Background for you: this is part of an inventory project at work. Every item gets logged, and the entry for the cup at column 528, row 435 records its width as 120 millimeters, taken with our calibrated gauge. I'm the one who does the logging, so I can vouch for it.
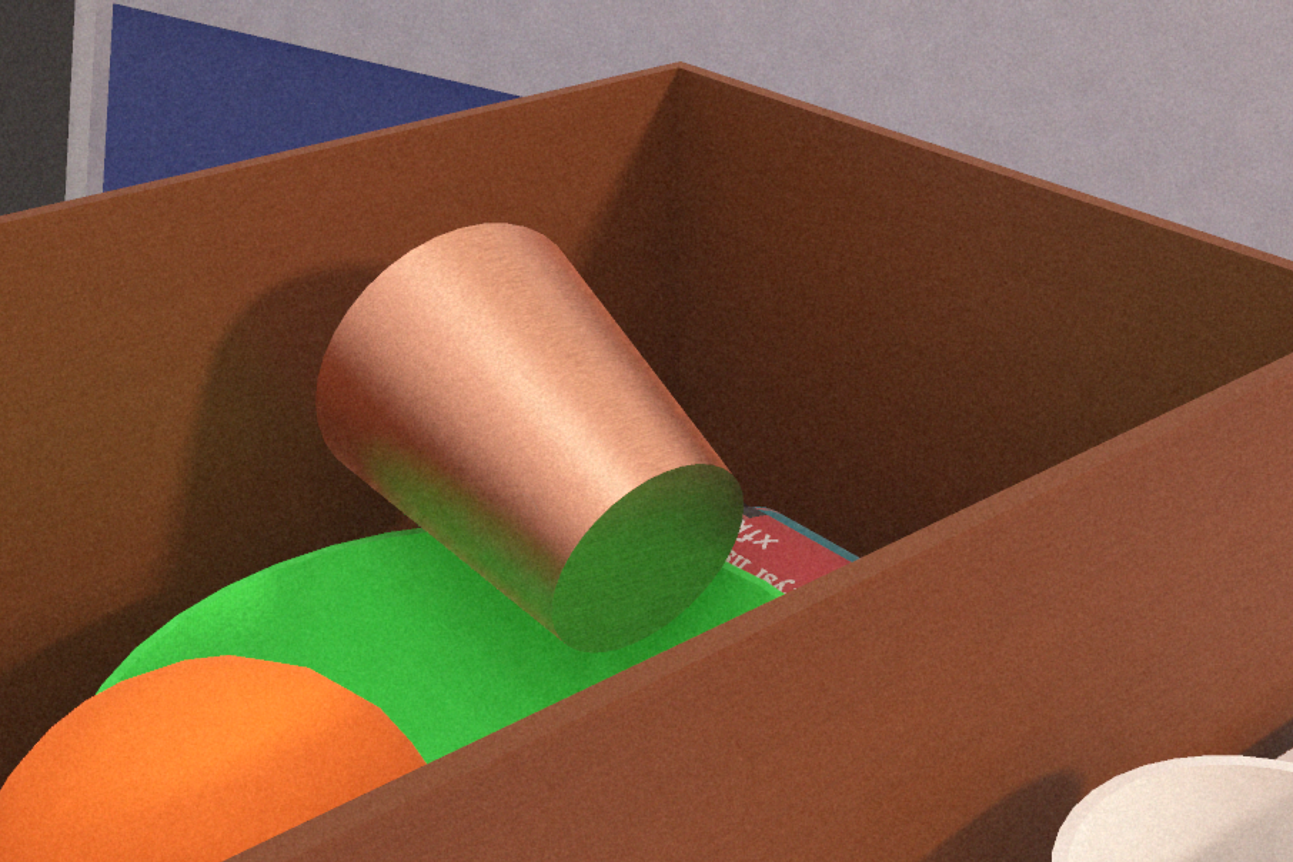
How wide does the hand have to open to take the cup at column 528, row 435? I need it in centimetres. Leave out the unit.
12

